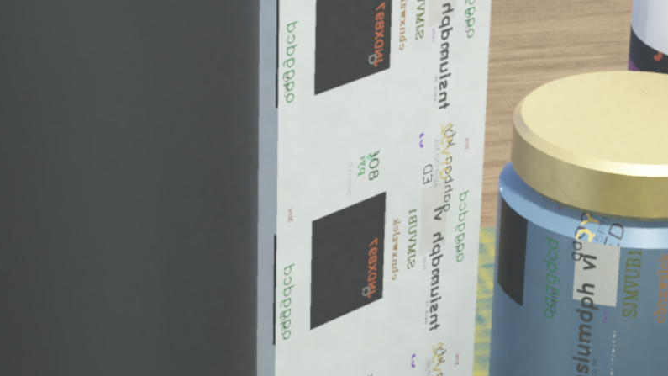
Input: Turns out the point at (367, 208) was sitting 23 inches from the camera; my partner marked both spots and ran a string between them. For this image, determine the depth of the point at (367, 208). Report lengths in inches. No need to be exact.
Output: 23 inches
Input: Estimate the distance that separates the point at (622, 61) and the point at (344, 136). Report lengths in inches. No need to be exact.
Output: around 105 inches
